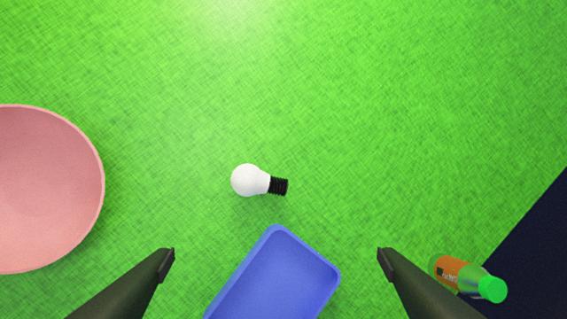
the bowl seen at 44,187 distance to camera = 0.39 m.
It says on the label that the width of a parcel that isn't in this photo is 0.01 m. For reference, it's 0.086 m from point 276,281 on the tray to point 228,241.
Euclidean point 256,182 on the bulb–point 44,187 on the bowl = 0.254 m.
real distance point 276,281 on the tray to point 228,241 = 0.086 m.
